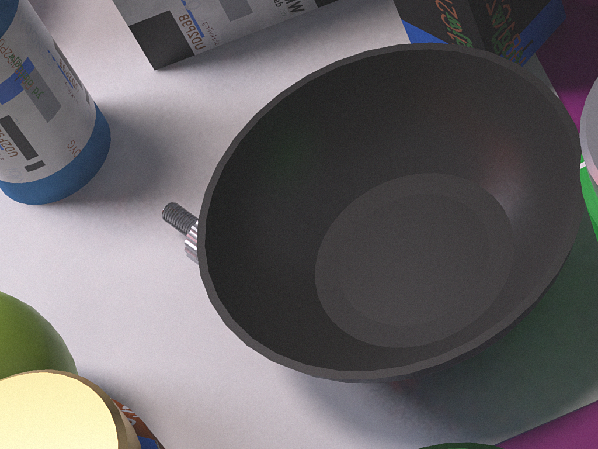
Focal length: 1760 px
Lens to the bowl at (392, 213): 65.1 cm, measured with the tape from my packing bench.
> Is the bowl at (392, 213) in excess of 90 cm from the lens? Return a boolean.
false
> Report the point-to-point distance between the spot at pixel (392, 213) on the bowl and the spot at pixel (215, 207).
about 6.7 cm
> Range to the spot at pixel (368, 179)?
about 66 cm
